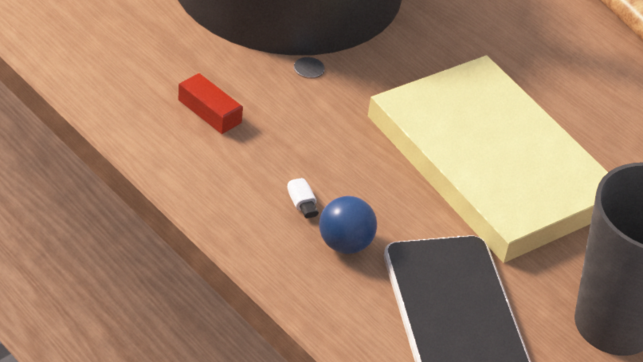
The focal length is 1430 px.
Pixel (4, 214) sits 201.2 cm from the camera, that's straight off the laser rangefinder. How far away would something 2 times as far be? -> 402.4 cm
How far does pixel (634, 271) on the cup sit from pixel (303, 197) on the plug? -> 23 cm
